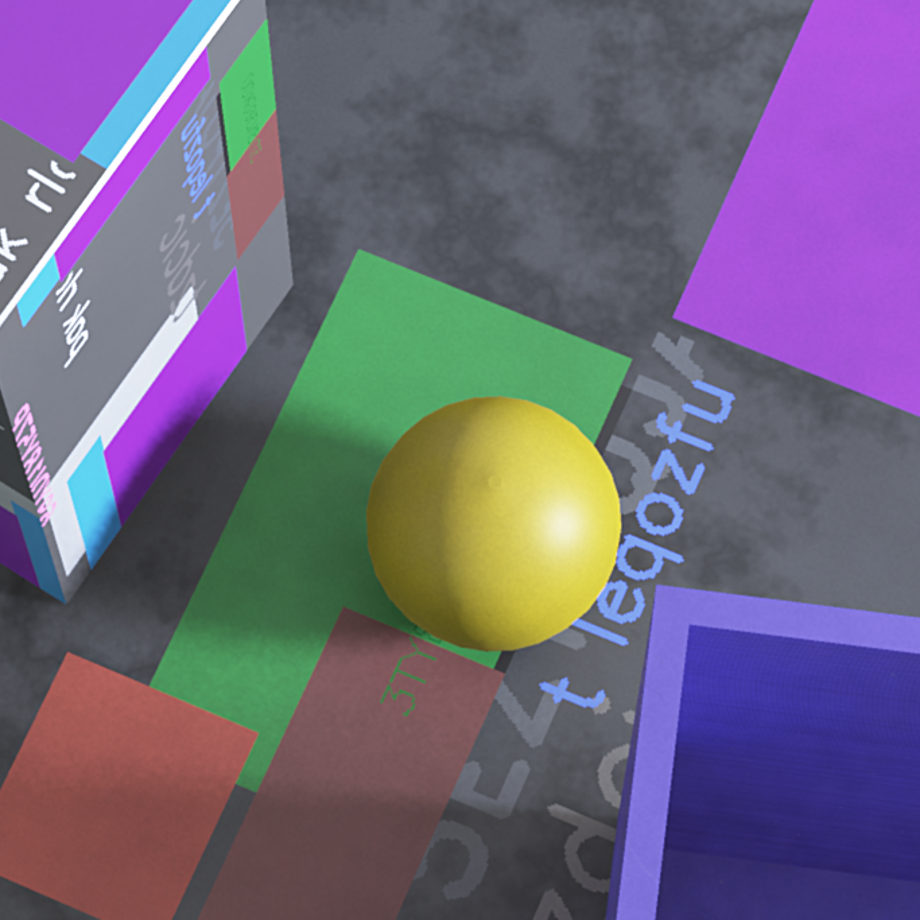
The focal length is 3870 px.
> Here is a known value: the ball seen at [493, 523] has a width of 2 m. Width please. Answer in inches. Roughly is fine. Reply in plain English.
2 m can't be right. It looks like about 2 in.
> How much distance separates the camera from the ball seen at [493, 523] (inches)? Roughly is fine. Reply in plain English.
The depth is 33 in.
